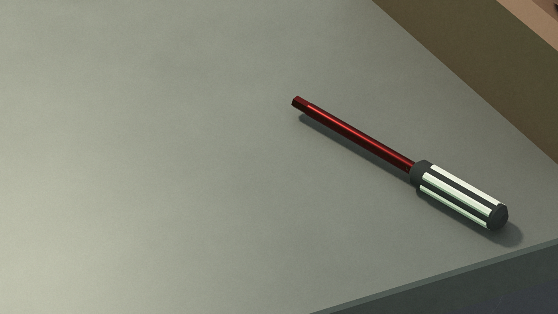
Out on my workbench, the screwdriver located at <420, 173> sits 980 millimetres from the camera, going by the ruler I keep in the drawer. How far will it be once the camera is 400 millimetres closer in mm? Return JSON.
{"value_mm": 580}

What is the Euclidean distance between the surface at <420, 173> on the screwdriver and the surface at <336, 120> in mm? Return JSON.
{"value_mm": 59}

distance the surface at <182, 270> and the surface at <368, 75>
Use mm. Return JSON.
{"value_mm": 165}

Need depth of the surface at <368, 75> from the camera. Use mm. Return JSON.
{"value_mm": 1052}

